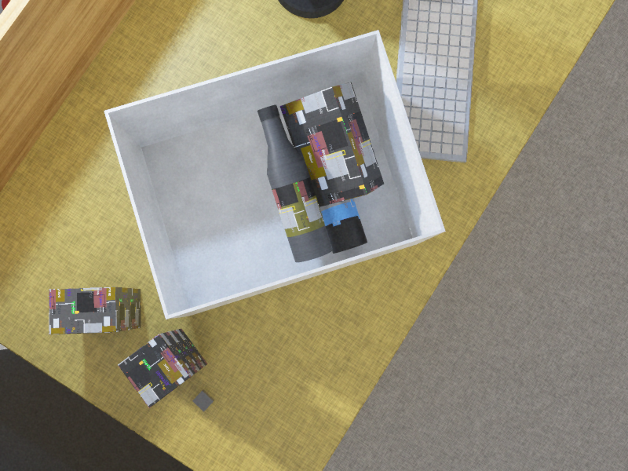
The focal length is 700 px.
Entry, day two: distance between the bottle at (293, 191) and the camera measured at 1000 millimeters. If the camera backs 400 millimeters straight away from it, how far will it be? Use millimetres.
1400 millimeters
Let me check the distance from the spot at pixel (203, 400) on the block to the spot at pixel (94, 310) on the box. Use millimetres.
around 247 millimeters
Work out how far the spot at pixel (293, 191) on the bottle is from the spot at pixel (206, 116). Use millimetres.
around 218 millimeters
